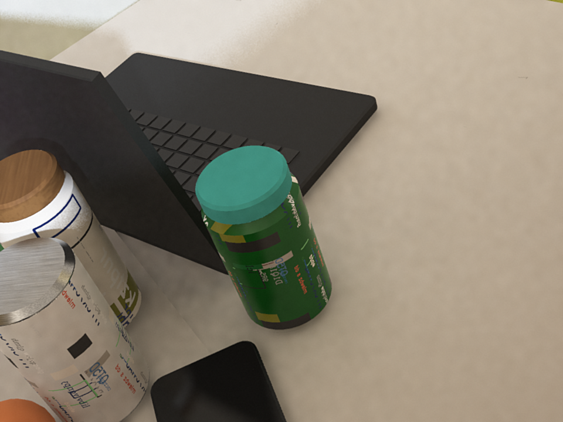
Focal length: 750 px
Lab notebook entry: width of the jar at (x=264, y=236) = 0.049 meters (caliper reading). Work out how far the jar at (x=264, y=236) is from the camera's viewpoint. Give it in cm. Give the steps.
Physical size ≈ 4.9 cm (given)
Opposite edges: (221, 257), (309, 217)
Size in the image = √((309 - 221)² + (257 - 217)²) = 97 px
Distance = focal length · physical size / size in the image = 750 · 4.9 / 97 = 37.9 cm
